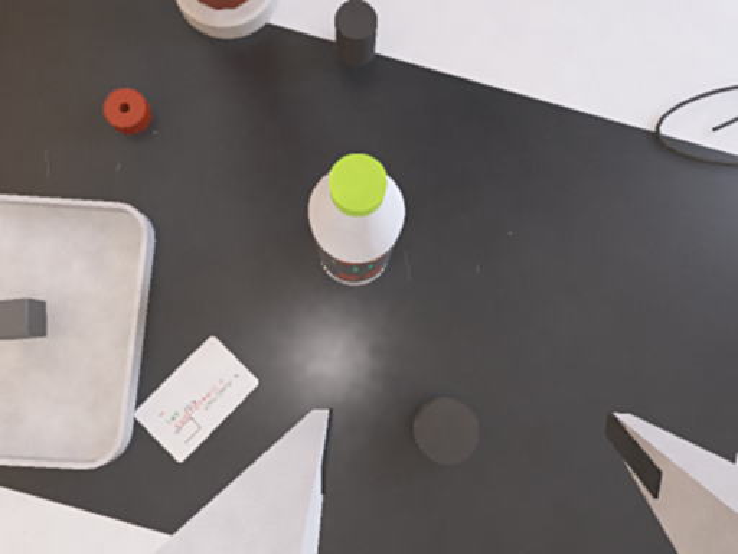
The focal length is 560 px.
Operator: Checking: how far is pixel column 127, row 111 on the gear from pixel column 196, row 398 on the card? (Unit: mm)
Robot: 248 mm
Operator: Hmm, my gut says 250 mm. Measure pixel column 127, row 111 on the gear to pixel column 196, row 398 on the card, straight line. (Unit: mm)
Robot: 248 mm
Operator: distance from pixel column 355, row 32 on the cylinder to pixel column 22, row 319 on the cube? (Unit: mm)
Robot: 337 mm
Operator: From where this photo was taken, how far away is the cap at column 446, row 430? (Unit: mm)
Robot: 426 mm
